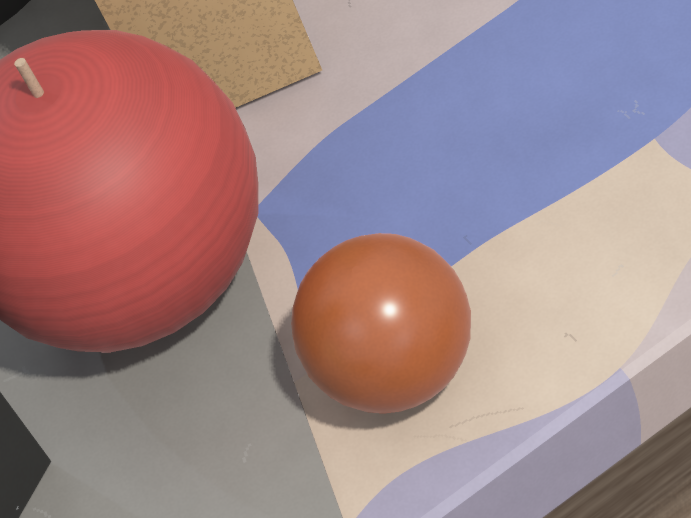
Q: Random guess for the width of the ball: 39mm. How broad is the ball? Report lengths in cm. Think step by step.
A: Distance ≈ 48.2 cm
Edges: (318, 386), (444, 260)
Apparent size = sqrt((444 - 318)^2 + (386 - 260)^2) = 178 px
Focal length ≈ 2210 px
Real size = distance * apparent size / focal length = 48.2 * 178 / 2210 = 3.9 cm
